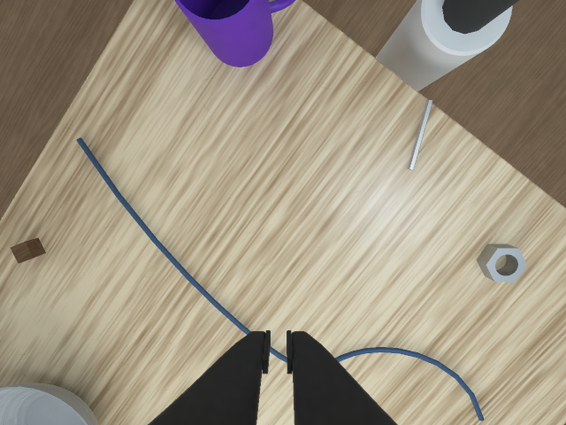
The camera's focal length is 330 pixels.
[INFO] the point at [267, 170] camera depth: 37.7 centimetres
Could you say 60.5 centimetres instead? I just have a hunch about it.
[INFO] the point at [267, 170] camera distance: 37.7 centimetres
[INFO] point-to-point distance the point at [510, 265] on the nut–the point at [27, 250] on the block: 55.5 centimetres
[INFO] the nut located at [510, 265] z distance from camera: 37.1 centimetres
